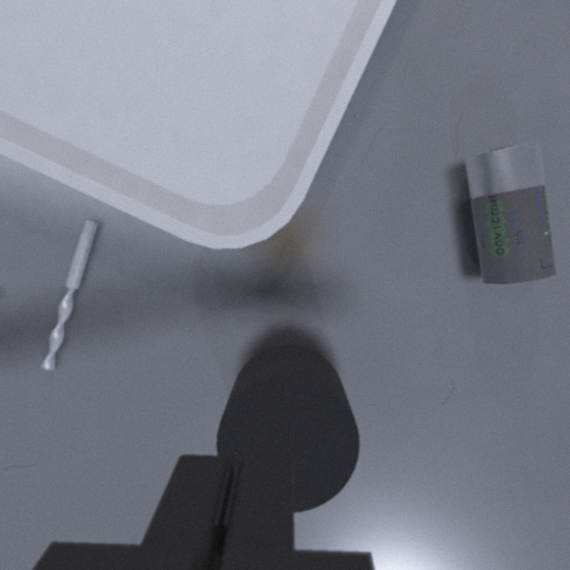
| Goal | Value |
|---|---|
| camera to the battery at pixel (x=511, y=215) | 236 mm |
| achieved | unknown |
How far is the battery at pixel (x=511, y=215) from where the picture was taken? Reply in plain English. The battery at pixel (x=511, y=215) has a depth from the camera of 235 mm.
